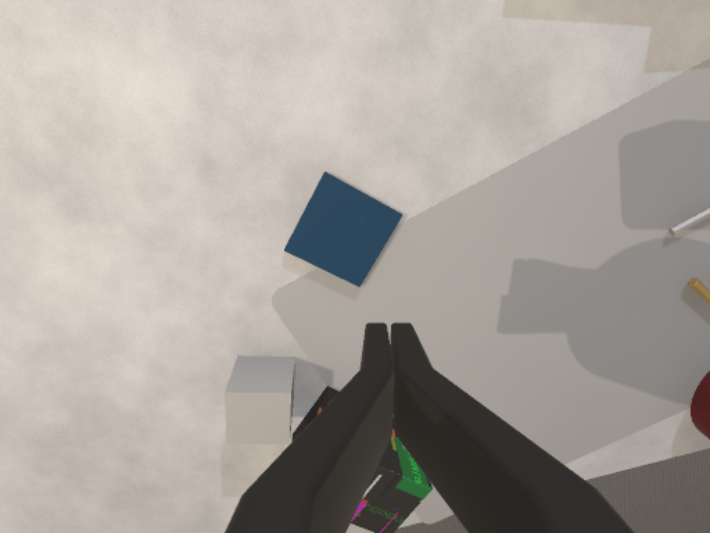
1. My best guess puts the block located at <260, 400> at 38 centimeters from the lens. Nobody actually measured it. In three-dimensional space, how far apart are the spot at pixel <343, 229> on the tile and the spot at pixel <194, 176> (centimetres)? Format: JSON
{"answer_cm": 8.4}
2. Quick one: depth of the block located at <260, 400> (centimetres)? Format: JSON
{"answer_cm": 21.9}
